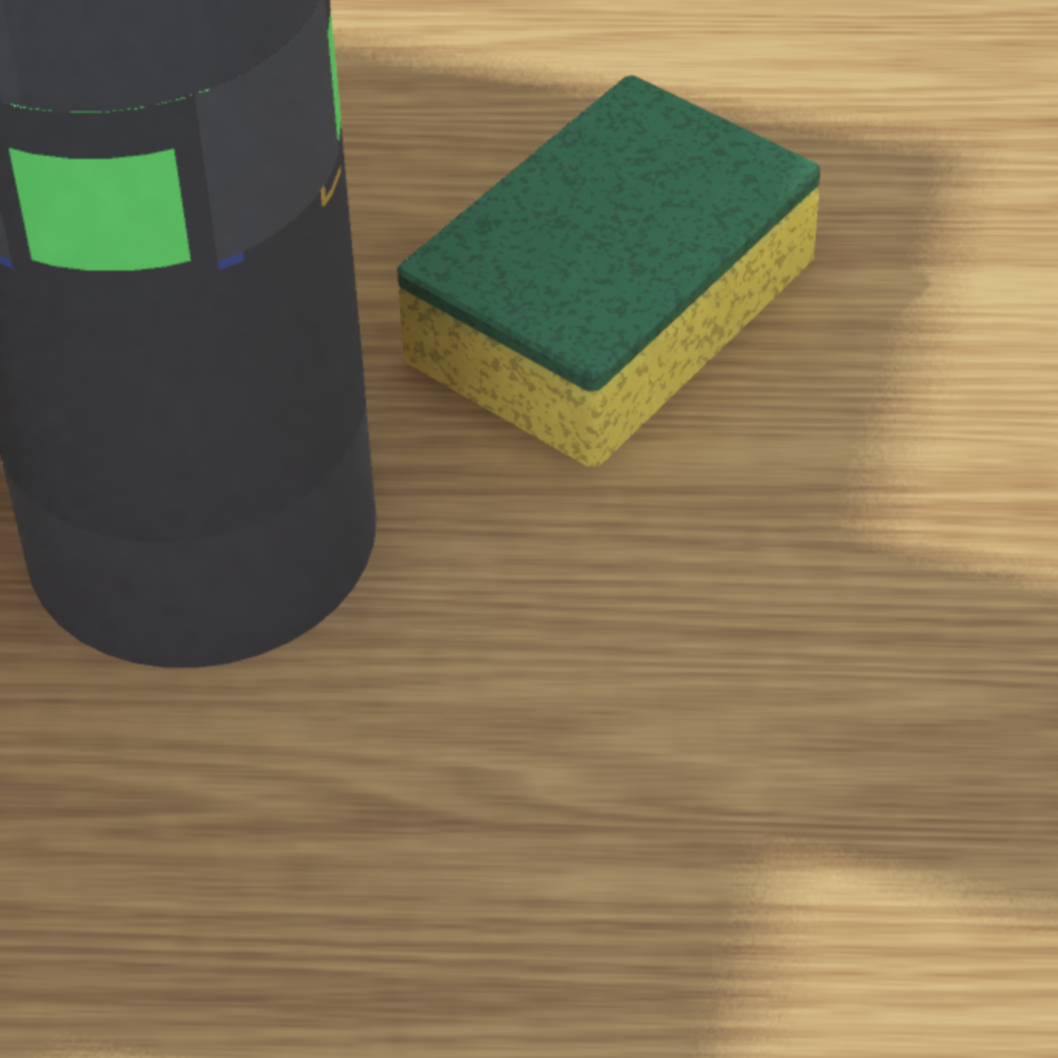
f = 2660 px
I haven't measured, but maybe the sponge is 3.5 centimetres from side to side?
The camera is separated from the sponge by 59.2 centimetres.
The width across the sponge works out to 6.3 centimetres.
